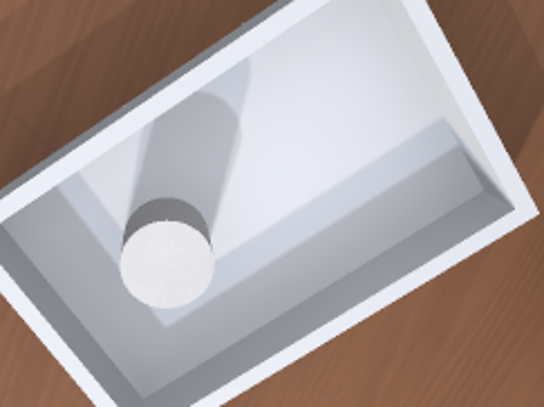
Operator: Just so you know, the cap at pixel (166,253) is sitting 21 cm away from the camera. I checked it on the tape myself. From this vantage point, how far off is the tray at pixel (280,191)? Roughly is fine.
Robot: 24 cm.
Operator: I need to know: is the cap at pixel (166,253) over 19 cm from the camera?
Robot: yep
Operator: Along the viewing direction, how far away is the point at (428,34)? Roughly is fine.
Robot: That's 21 cm.
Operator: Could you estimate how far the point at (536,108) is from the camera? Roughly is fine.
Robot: 25 cm.
